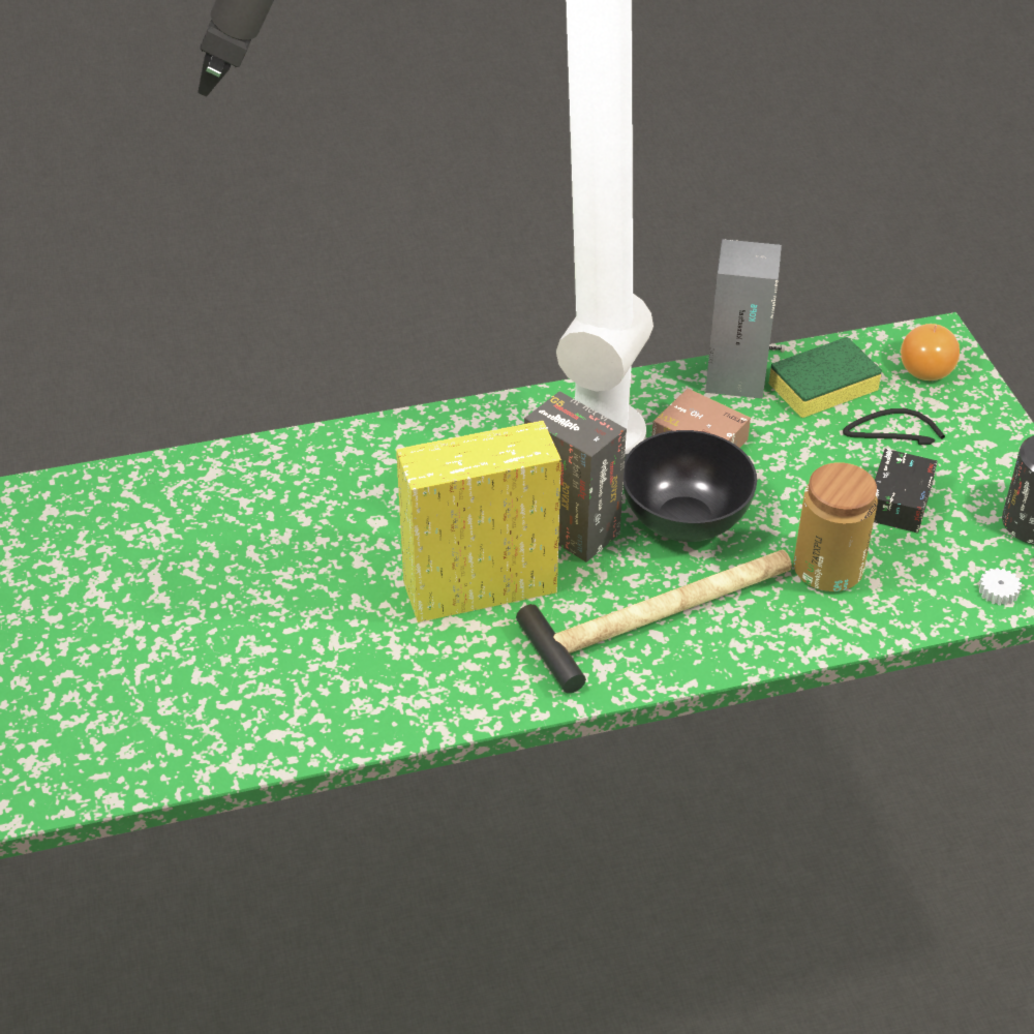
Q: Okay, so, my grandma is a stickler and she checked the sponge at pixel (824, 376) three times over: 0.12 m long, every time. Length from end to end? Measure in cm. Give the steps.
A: True span ~ 12.0 cm, as given
No estimate is needed, so the answer is 12.0 cm.
